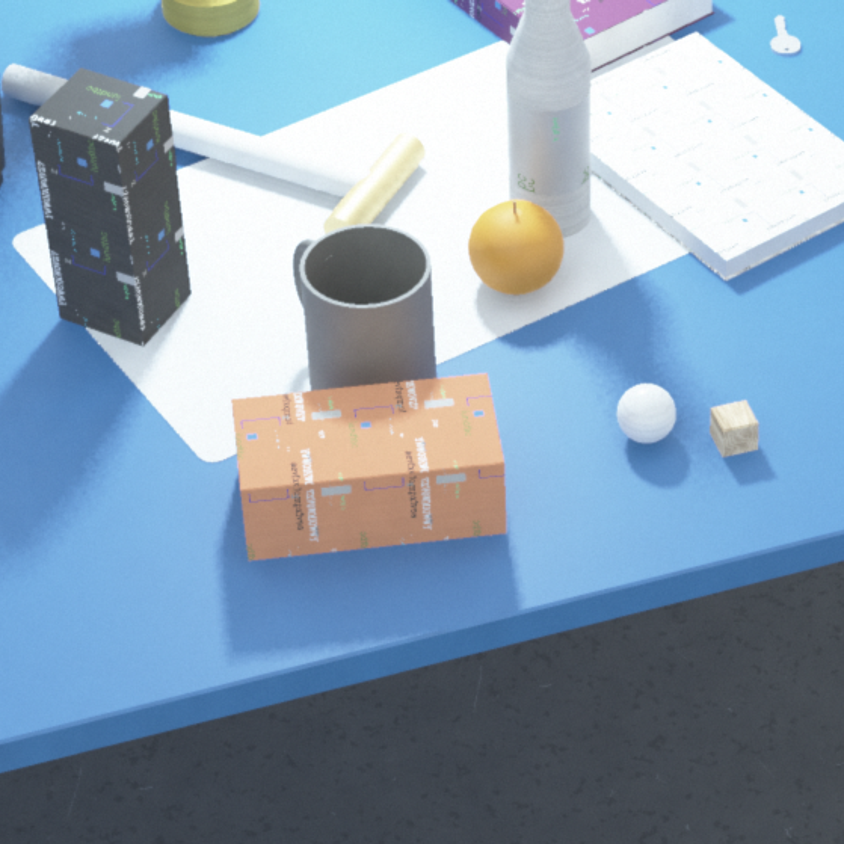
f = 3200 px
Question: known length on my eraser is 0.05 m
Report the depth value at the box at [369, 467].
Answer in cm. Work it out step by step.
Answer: True size: about 10.8 cm
Opposite edges: (362, 385), (379, 545)
Size in pixels = sqrt((379 - 362)^2 + (545 - 385)^2) = 161 px
Distance = focal length * true size / size in pixels = 3200 * 10.8 / 161 = 214.7 cm
